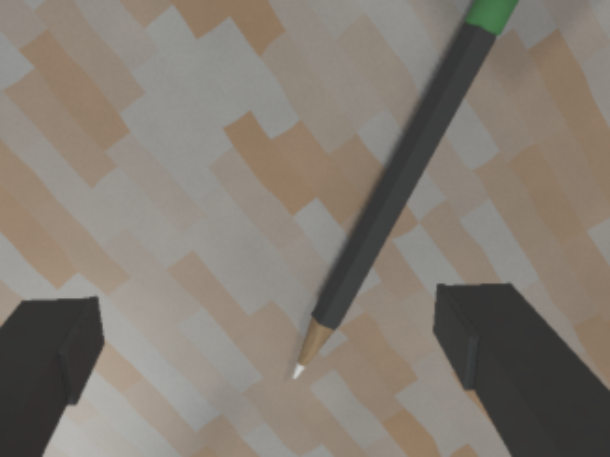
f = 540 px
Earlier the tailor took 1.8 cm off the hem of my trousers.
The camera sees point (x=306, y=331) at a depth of 18.3 cm.
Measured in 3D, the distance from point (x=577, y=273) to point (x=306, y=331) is 9.2 cm.
